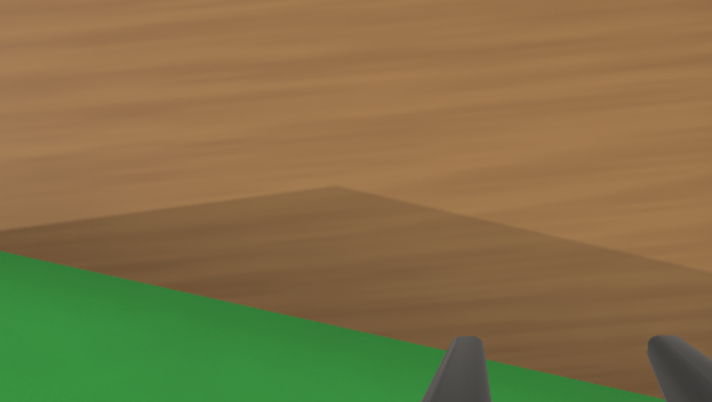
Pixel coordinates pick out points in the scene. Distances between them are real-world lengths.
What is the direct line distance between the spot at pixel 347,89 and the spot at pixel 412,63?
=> 18 mm
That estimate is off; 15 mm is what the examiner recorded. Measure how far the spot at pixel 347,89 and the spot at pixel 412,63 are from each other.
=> 15 mm
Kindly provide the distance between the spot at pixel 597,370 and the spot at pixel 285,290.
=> 74 mm
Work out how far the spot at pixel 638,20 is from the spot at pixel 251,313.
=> 106 mm
